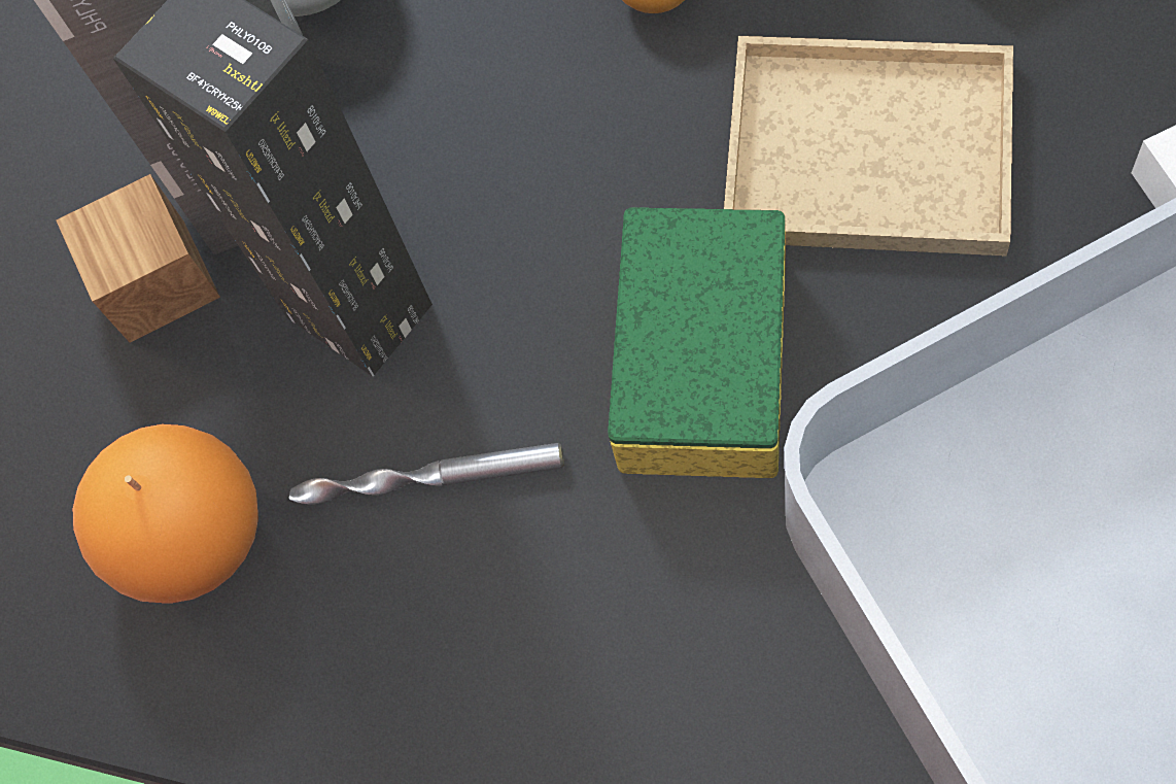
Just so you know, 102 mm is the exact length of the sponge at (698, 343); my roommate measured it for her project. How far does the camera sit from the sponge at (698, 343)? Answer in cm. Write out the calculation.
Real span = 10.2 cm (your figure)
Endpoints: (692, 475), (701, 210)
Span in the image = √((701 − 692)² + (475 − 210)²) = 265 px
Focal length ≈ 1710 px
Depth = focal length × real span / span in the image = 1710 × 10.2 / 265 = 65.8 cm
